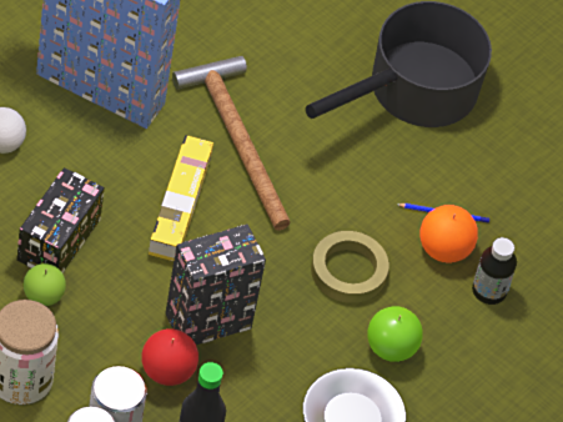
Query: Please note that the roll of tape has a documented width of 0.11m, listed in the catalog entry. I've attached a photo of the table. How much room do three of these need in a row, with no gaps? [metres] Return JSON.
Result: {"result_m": 0.33}
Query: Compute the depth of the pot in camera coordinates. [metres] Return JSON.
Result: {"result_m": 4.64}
